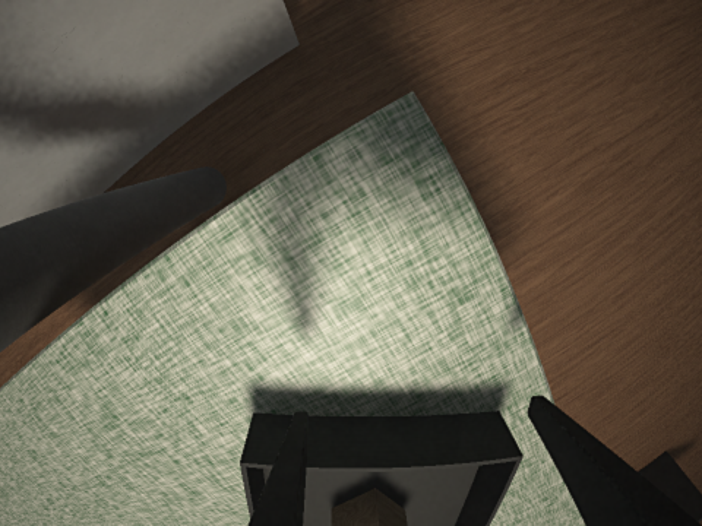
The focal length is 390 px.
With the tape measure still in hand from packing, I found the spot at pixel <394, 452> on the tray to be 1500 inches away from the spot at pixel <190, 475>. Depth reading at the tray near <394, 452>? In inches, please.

Looks like 6.8 inches.

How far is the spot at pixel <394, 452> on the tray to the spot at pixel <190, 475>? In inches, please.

It looks closer to 5.5 inches, so I'd double-check that 1500 inches.

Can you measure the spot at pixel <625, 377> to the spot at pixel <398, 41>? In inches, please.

46.6 inches

